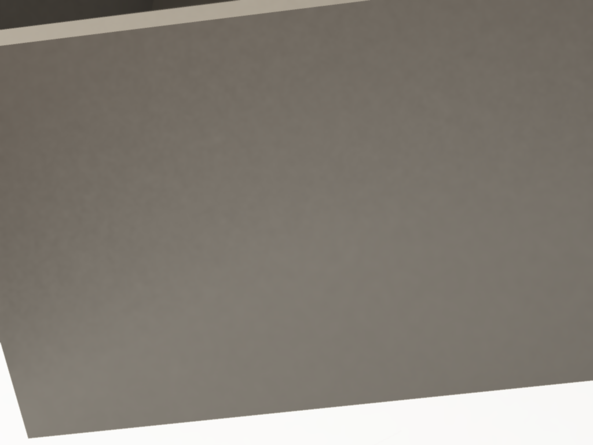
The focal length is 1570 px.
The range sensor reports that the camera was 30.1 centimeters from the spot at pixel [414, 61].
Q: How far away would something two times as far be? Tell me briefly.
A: That would be 60.2 centimeters.
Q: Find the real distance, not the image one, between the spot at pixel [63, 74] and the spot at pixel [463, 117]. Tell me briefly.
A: Straight line: 7.8 centimeters.
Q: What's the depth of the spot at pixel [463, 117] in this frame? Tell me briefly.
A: That's 30.7 centimeters.
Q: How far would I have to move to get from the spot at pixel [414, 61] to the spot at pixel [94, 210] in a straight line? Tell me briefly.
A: It comes to 7.2 centimeters.
